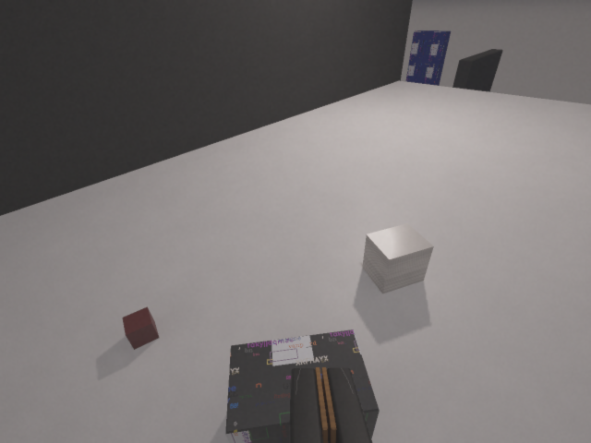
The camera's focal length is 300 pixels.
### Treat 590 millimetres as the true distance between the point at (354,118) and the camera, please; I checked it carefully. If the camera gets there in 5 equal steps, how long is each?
118 millimetres

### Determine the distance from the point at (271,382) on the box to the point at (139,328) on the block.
109 millimetres

